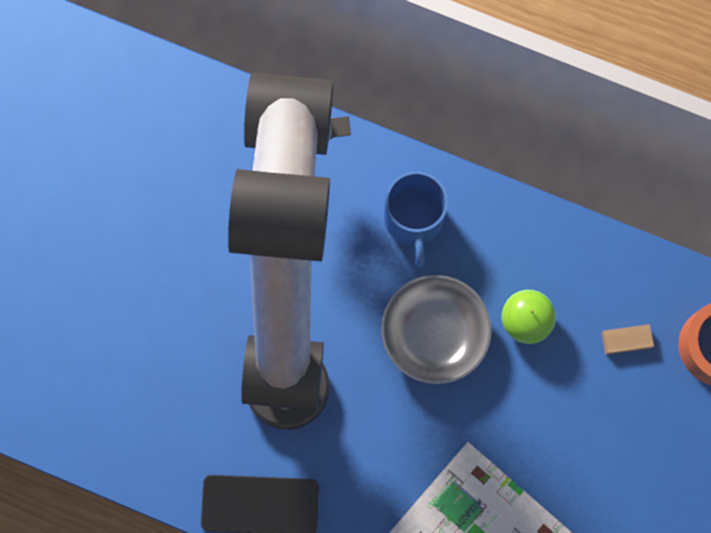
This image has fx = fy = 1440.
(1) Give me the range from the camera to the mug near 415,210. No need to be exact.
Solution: roughly 1.8m
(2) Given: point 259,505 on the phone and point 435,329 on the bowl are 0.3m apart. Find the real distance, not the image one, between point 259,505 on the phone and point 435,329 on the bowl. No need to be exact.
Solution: 0.3m
